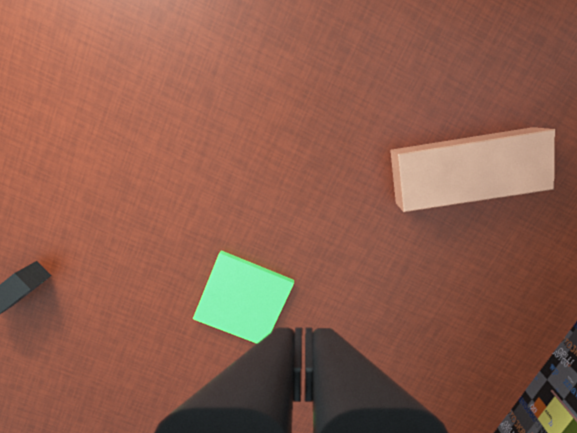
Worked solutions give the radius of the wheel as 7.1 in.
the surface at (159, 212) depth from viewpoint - 16 in
